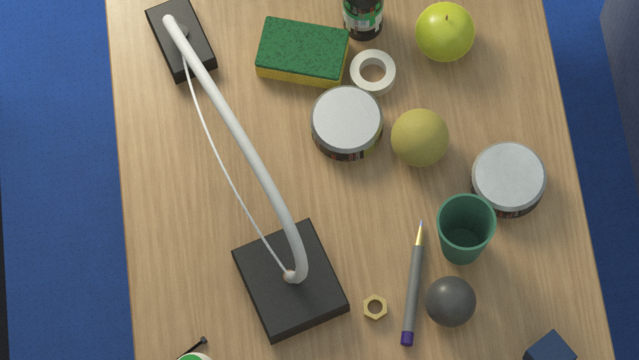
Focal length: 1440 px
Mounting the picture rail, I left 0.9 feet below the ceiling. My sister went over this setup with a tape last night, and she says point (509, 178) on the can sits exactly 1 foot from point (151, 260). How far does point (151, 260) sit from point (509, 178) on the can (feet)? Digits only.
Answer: 1
